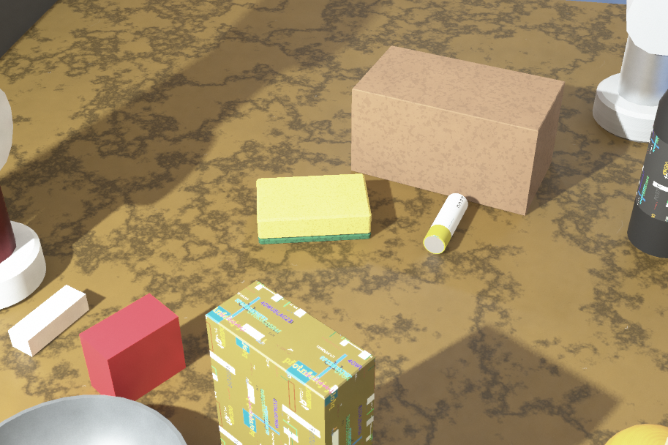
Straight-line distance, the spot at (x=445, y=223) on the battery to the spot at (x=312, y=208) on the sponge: 12.2 centimeters.
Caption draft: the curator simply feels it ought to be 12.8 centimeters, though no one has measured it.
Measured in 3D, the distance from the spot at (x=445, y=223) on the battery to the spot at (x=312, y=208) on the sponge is 12.2 centimeters.
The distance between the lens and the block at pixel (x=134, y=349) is 66.7 centimeters.
